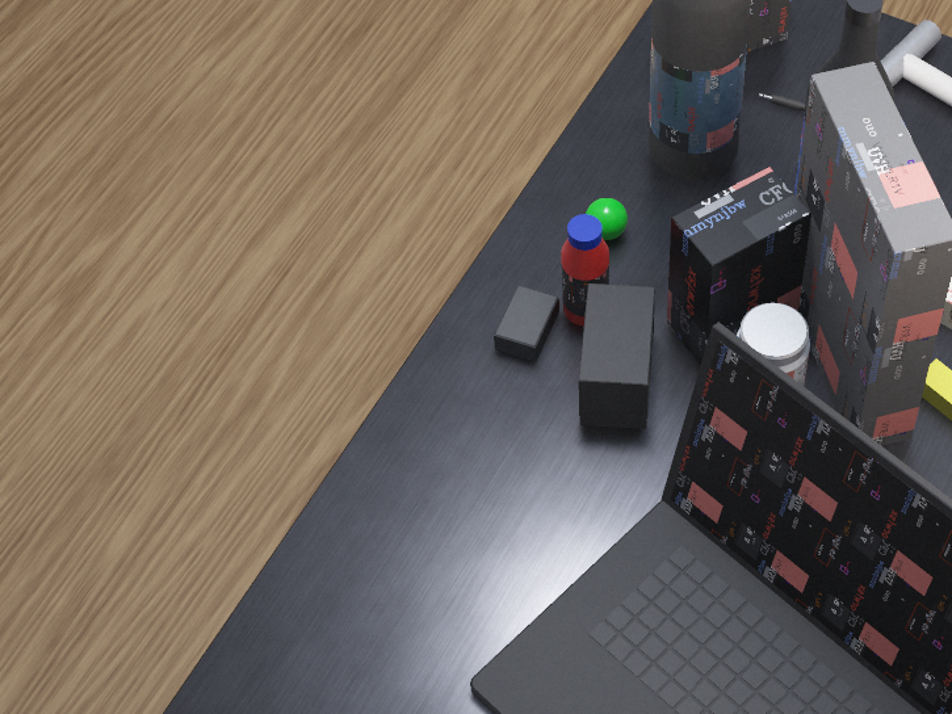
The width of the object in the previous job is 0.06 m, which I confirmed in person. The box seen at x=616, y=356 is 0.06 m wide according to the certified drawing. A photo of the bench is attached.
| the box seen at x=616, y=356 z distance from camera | 1.66 m |
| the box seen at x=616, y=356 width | 0.06 m |
